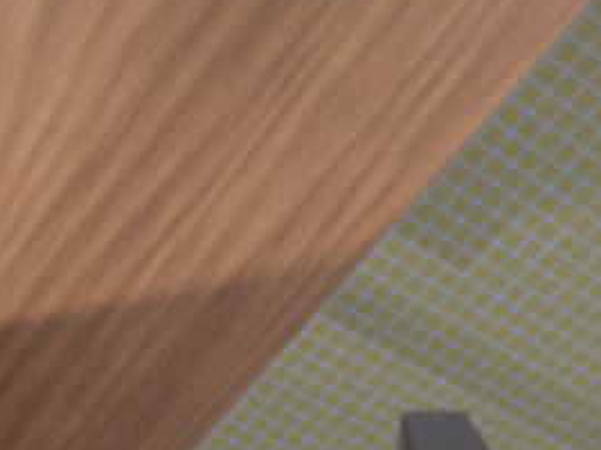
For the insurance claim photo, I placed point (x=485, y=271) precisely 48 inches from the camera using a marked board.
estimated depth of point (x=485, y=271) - 48 inches
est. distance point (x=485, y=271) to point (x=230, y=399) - 30.6 inches
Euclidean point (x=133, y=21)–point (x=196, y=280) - 6.2 inches
